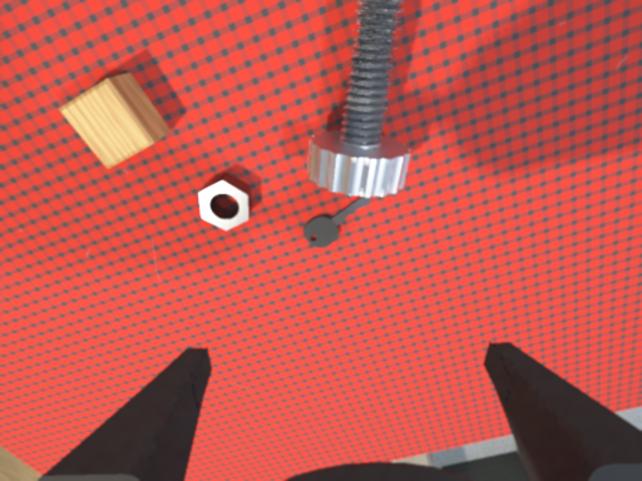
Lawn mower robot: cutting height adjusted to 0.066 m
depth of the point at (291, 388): 0.298 m
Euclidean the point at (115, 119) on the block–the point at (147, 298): 0.128 m
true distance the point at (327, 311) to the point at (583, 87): 0.194 m
